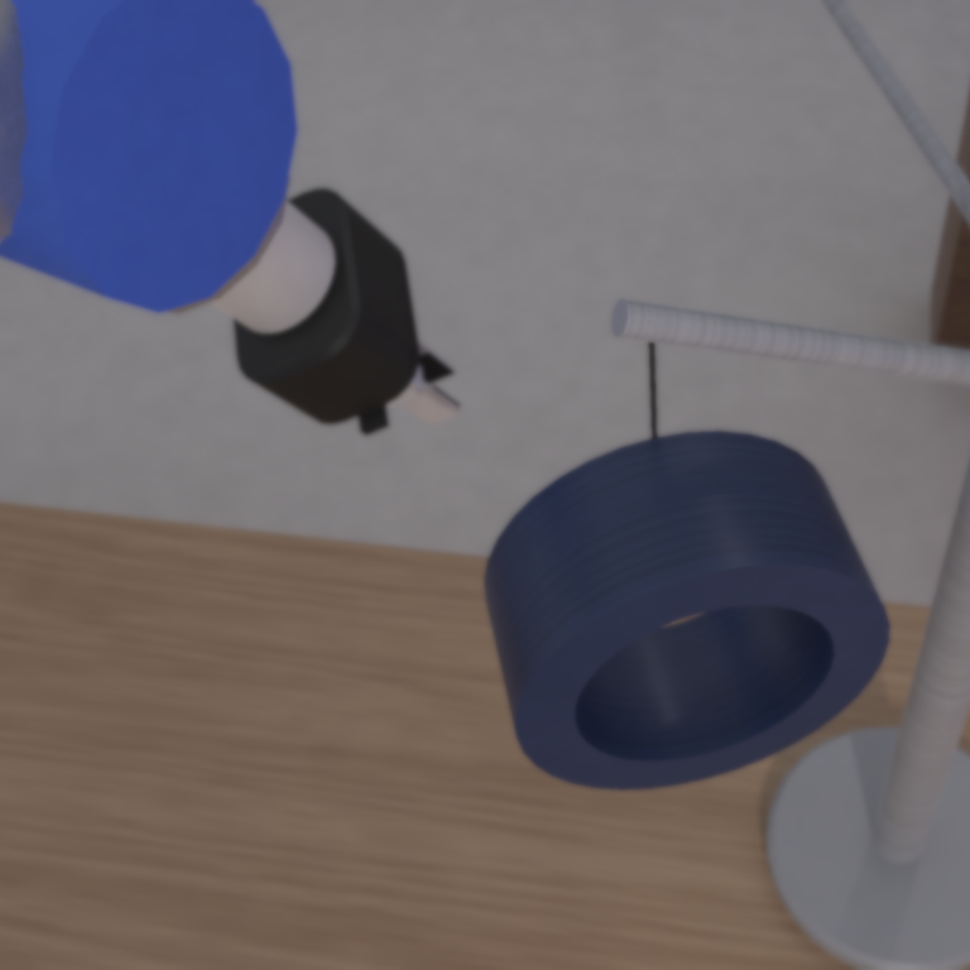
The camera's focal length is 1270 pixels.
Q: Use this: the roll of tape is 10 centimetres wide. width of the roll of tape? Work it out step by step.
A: Physical size ≈ 10.0 cm (from the question)
There's nothing to calculate: the width is 10.0 cm.
